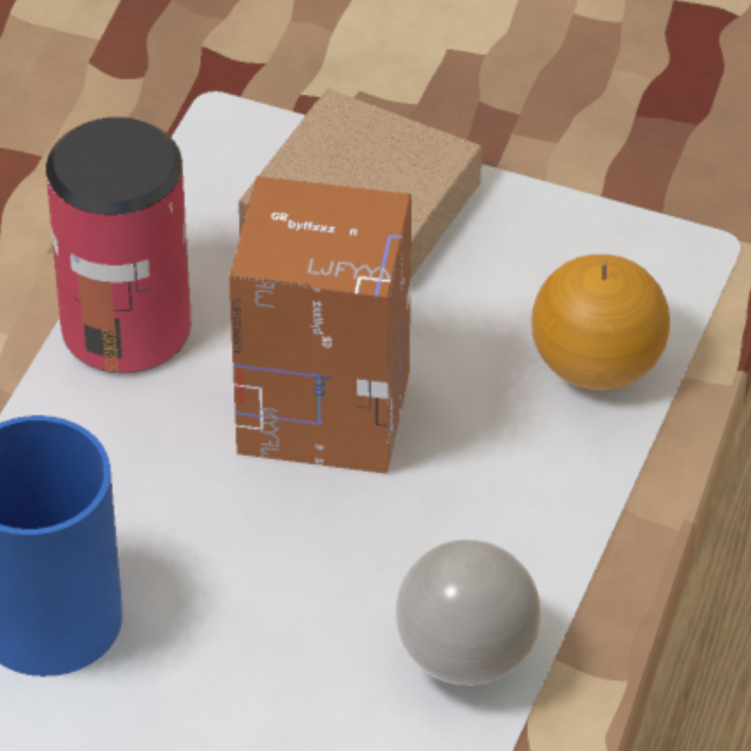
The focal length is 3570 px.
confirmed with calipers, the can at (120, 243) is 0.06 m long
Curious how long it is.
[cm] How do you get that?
Actual size = 6.0 cm (your figure)
No estimate is needed, so the answer is 6.0 cm.
